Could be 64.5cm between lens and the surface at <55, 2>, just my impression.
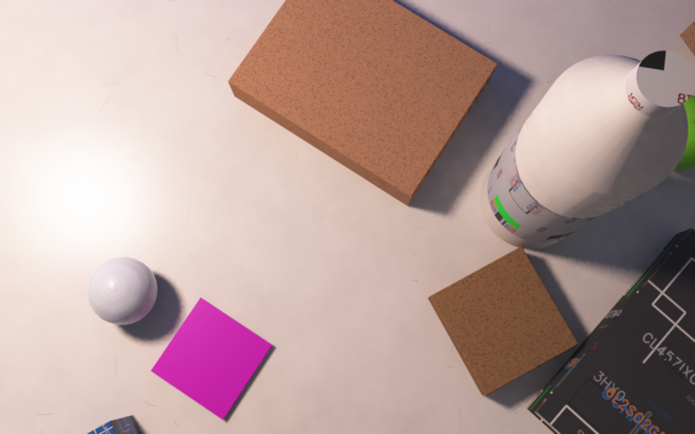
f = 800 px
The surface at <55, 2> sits 74.3cm from the camera.
